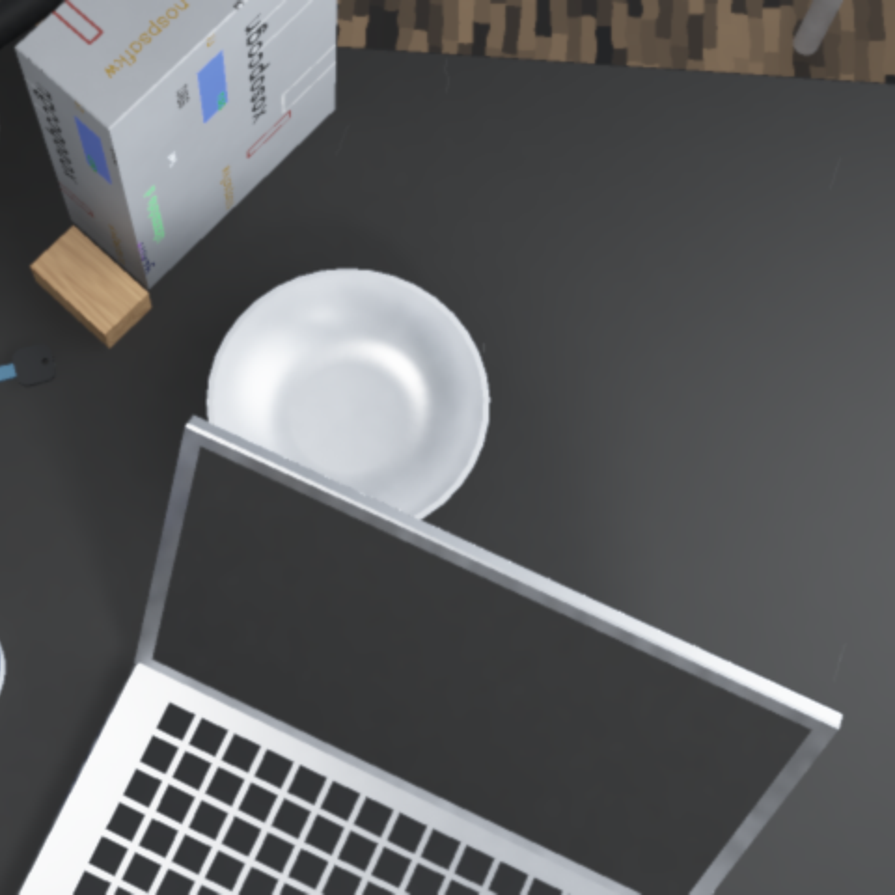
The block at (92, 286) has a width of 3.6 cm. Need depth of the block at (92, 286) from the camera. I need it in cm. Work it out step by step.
Actual size ≈ 3.6 cm (your figure)
Edges: (68, 310), (112, 262)
Apparent size = √((112 - 68)² + (310 - 262)²) = 65 px
Focal length ≈ 1830 px
Depth = focal length × actual size / apparent size = 1830 × 3.6 / 65 = 101.4 cm
